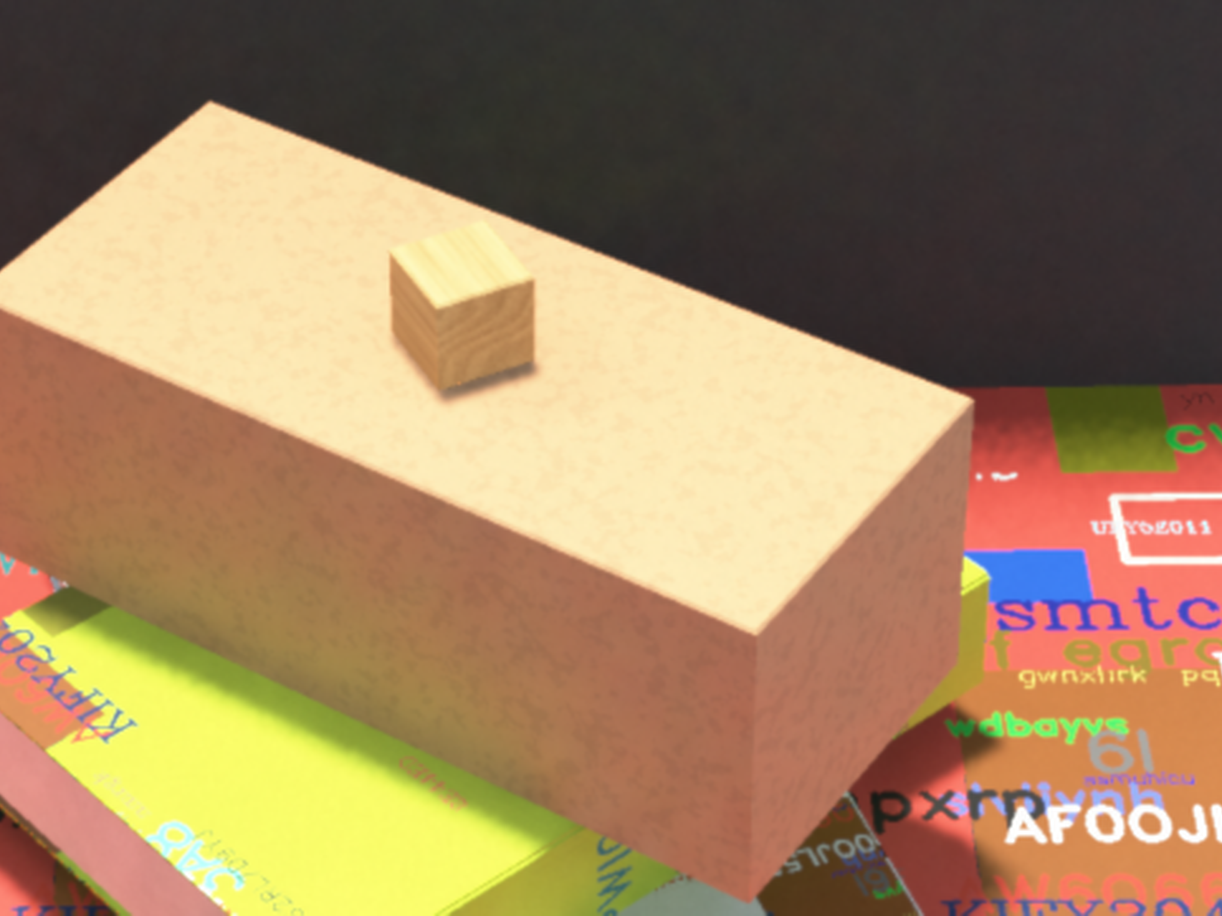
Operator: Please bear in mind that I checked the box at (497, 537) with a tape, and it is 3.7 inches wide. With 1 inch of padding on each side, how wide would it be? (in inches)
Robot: 5.7
